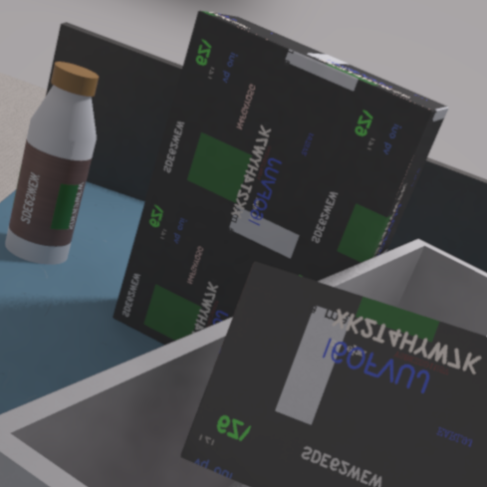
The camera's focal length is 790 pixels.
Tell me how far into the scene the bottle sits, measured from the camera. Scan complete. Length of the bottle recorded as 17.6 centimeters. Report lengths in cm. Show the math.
Actual size ≈ 17.6 cm (given)
Edges: (35, 262), (76, 65)
Size in the image = √((76 - 35)² + (262 - 65)²) = 201 px
Distance from the camera = focal length × actual size / size in the image = 790 × 17.6 / 201 = 69.2 cm
